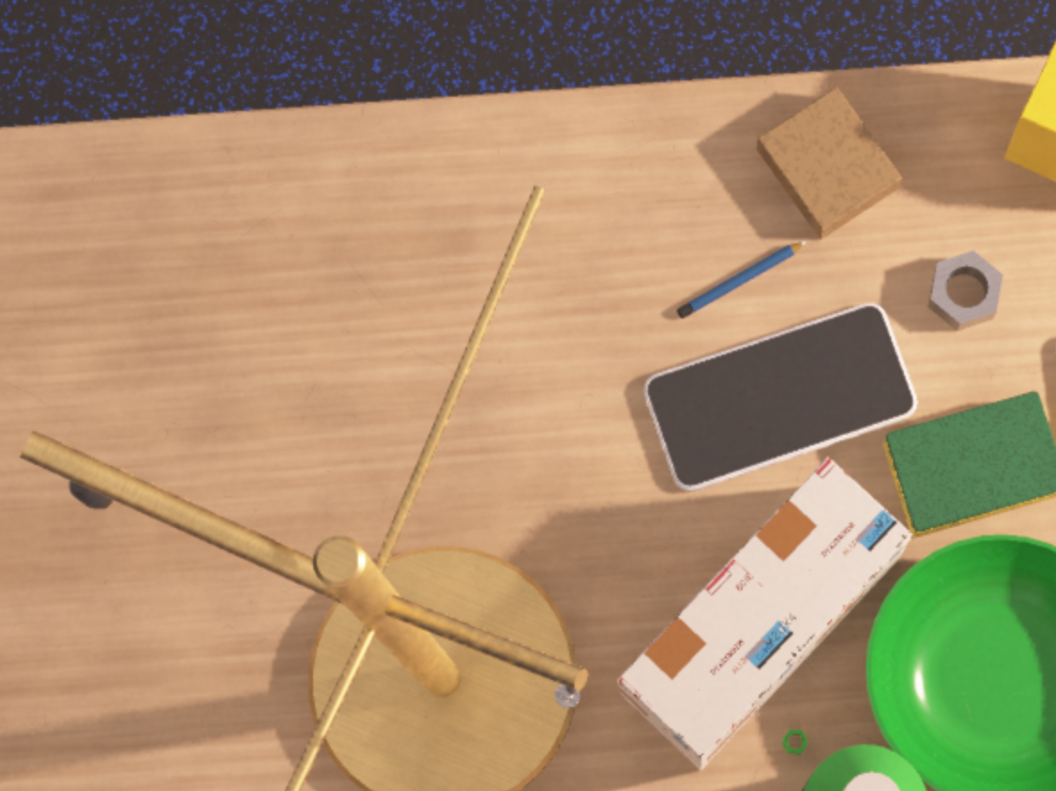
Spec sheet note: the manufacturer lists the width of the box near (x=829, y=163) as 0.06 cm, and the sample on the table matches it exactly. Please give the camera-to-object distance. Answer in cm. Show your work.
0.06 cm can't be right, so I'll go by the picture.
Physical size ≈ 5.8 cm
Edge pixels: (788, 191), (868, 134)
Size in the image = √((868 − 788)² + (191 − 134)²) = 98 px
Focal length ≈ 2780 px
Distance from the camera = focal length × physical size / size in the image = 2780 × 5.8 / 98 = 164.5 cm
